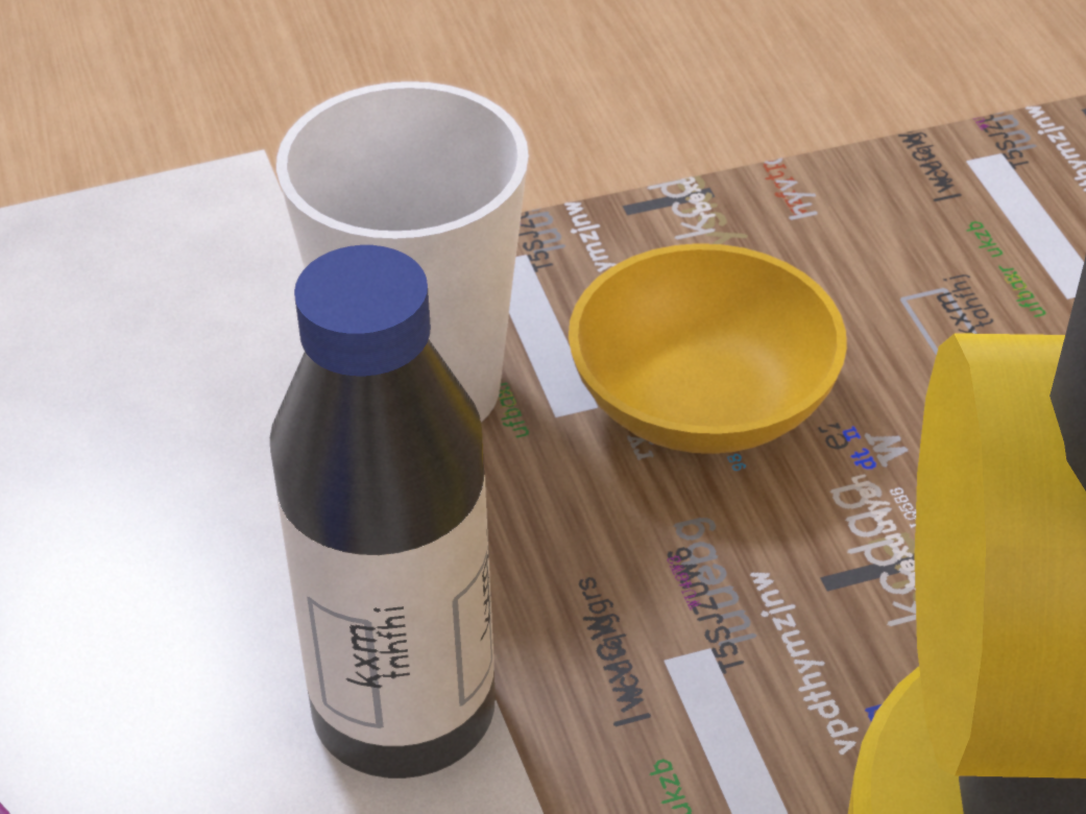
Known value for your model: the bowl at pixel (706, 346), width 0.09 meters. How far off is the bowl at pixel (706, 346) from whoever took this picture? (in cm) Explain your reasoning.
Real span = 9.0 cm, as given
Opposite edges: (569, 341), (844, 355)
Span in pixels = √((844 - 569)² + (355 - 341)²) = 275 px
Focal length ≈ 2060 px
Depth = focal length × real span / span in pixels = 2060 × 9.0 / 275 = 67.4 cm
